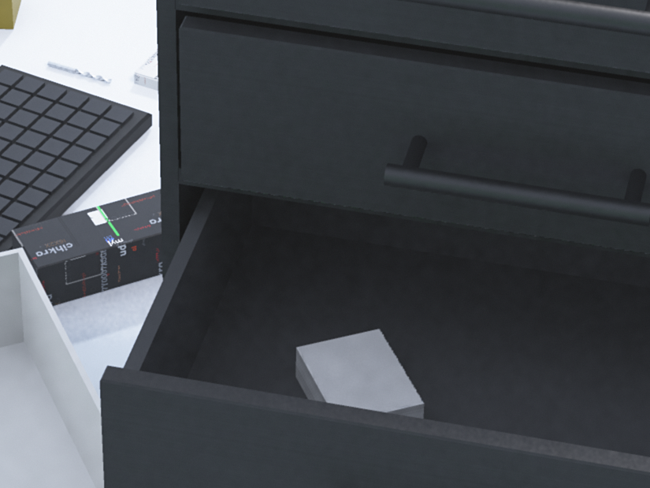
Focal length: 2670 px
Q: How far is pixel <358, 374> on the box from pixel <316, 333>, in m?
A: 0.07 m
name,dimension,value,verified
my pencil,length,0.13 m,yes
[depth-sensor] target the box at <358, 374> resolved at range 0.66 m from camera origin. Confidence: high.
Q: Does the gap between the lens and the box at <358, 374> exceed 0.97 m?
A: No
